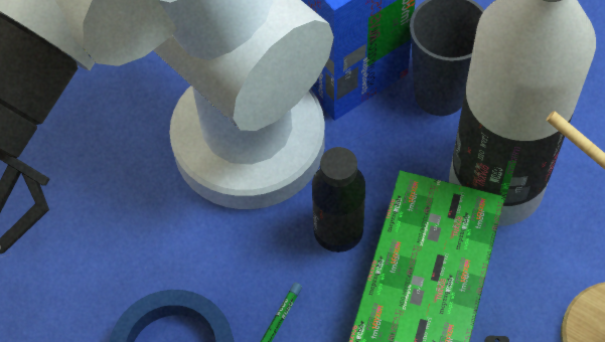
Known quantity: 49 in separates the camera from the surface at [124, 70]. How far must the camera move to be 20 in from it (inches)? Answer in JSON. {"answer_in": 29}
